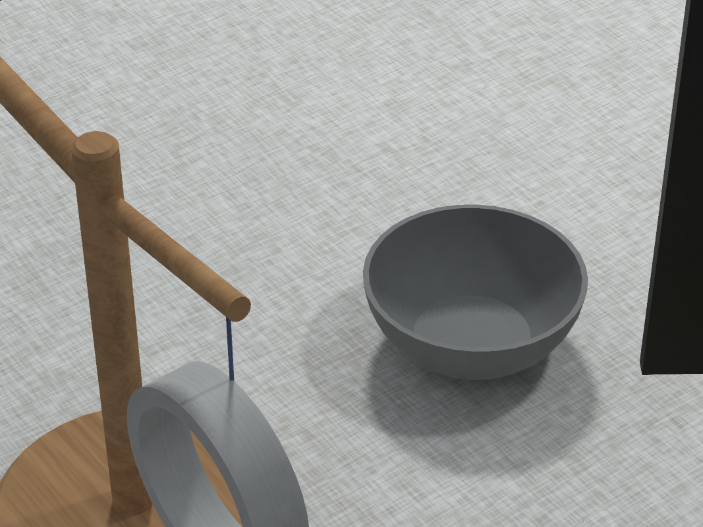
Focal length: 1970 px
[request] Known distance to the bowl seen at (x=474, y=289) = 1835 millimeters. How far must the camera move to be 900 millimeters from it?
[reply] It works out to 935 millimeters.
